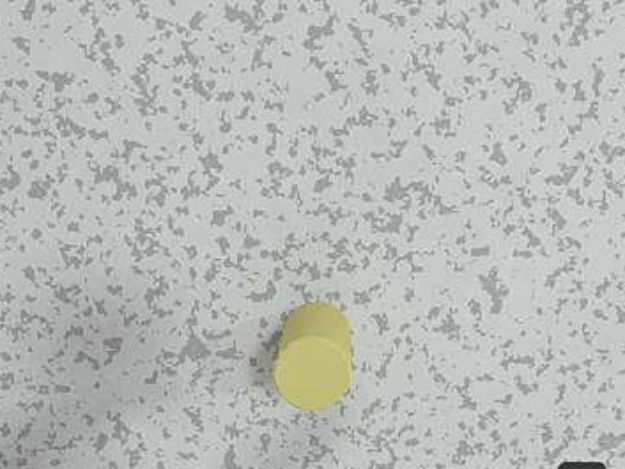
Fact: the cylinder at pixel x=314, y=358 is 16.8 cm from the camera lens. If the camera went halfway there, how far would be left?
8.4 cm
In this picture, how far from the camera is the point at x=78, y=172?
about 19.7 cm
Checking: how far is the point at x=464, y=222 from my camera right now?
about 19.3 cm
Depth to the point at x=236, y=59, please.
about 18.7 cm
